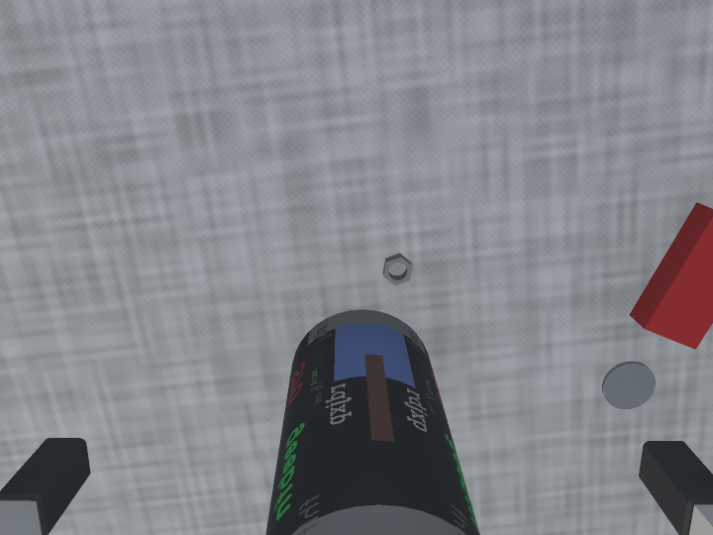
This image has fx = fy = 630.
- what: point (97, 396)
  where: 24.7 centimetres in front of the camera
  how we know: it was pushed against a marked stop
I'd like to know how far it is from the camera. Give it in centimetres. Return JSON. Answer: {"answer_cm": 24.7}
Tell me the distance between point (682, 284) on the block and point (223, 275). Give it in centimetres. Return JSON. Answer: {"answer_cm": 16.4}
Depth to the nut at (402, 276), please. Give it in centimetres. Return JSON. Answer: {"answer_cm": 23.1}
